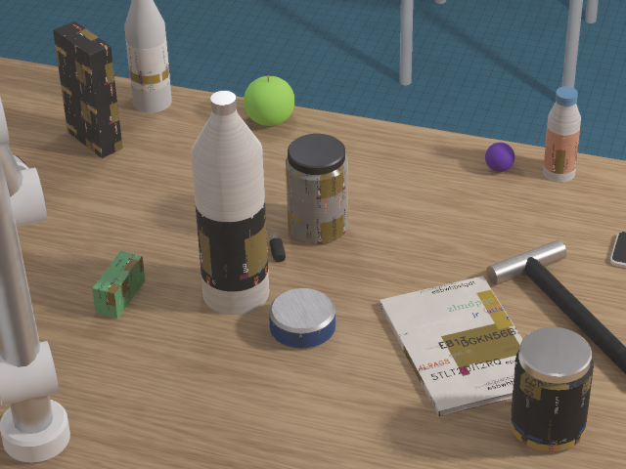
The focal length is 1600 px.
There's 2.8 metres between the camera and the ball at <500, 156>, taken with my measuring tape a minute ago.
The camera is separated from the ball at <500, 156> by 2.8 metres.
